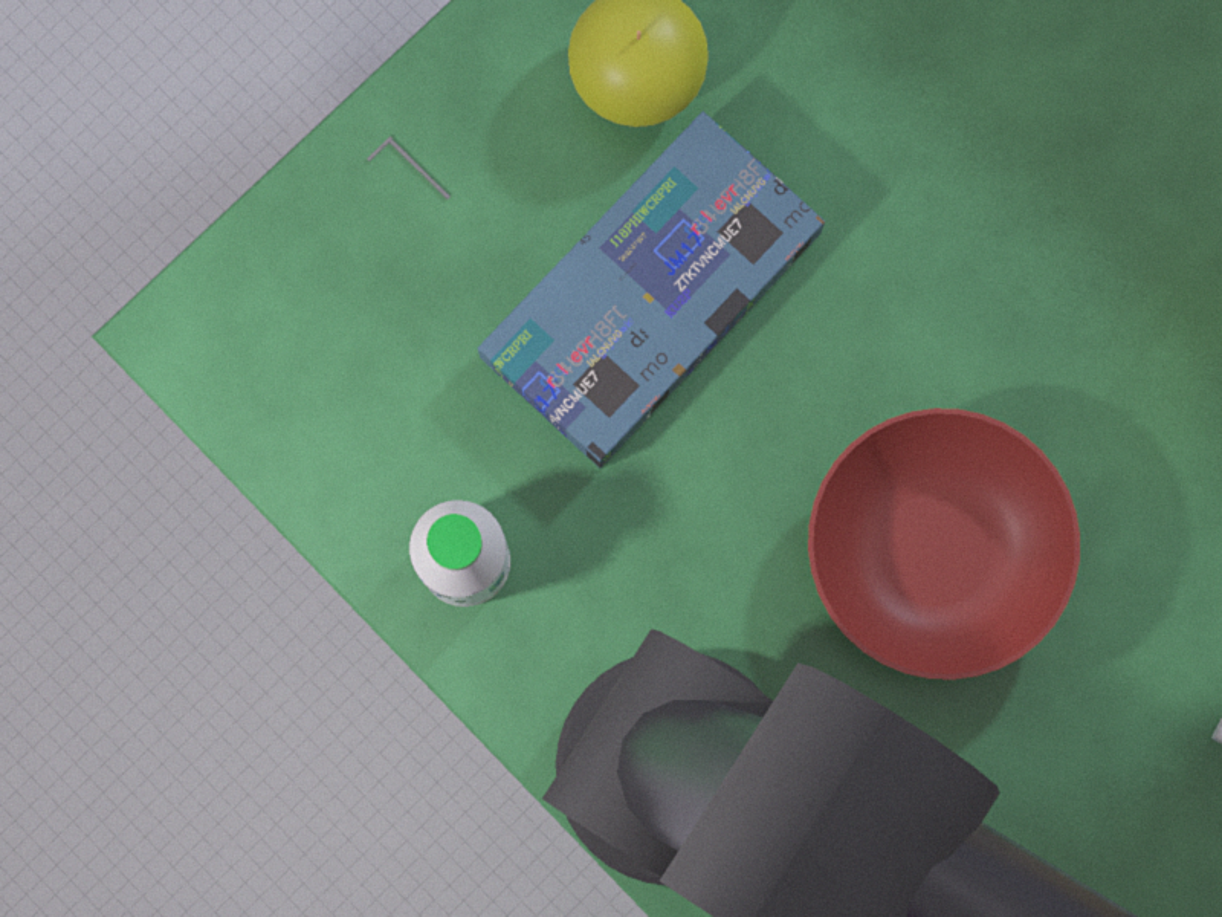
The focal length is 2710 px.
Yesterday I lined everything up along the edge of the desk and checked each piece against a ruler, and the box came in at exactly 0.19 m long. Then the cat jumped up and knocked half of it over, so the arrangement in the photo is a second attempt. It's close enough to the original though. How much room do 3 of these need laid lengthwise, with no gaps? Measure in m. 0.57 m
